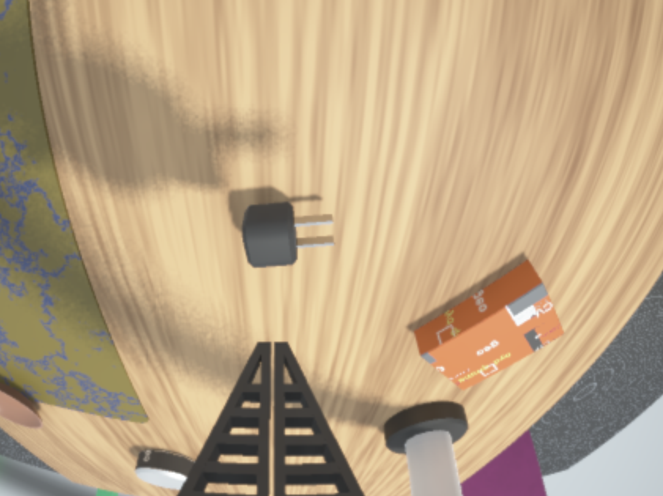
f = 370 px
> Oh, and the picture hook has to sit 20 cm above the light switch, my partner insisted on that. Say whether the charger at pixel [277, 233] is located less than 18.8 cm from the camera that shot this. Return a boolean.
true
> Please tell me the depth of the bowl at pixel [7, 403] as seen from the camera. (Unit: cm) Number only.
30.4
